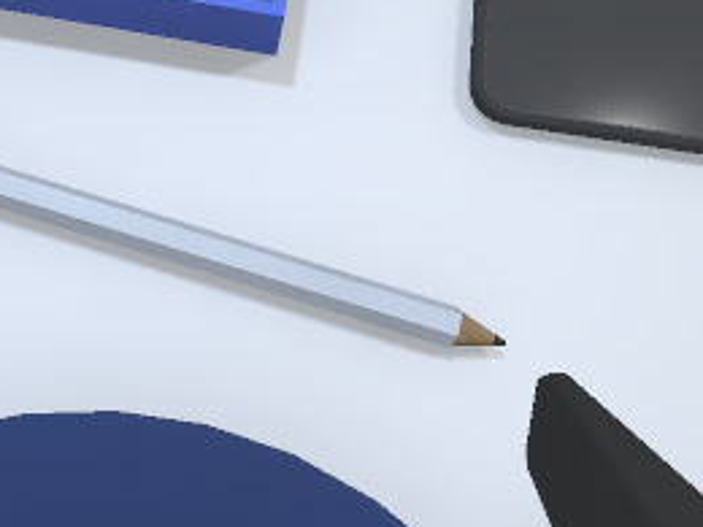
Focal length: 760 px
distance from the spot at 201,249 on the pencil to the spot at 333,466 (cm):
5.9
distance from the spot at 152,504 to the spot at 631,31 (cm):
17
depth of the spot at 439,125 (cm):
20.5
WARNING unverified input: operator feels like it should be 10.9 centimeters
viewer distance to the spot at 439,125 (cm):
20.5
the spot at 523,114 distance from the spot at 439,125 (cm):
2.1
